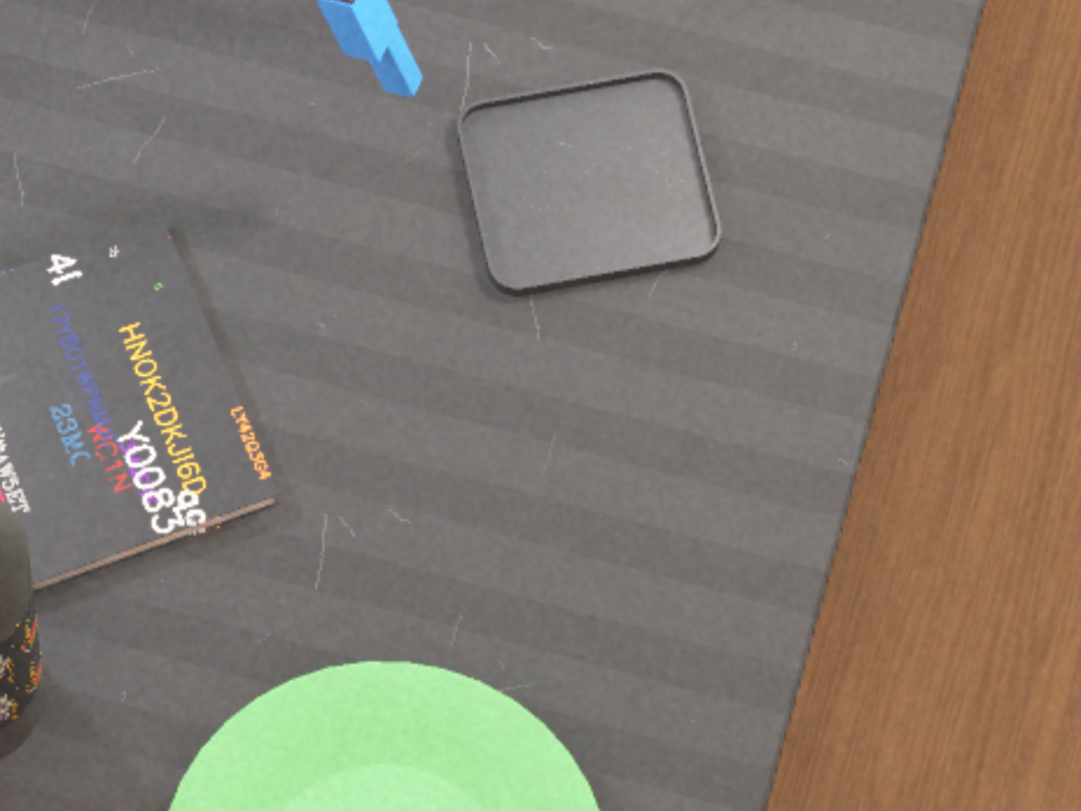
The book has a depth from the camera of 3.39 m.
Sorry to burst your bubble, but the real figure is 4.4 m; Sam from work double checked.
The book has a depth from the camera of 4.4 m.
